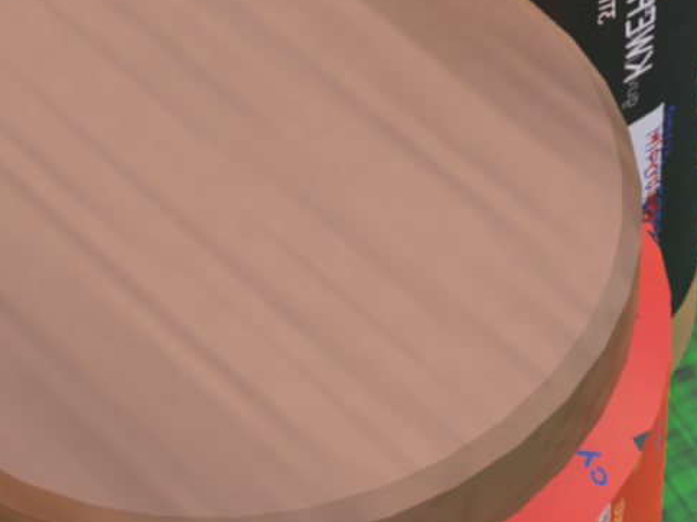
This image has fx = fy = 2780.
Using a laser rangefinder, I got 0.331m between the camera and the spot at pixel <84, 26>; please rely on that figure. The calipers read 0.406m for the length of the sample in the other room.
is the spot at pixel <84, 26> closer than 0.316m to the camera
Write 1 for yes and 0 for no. 0
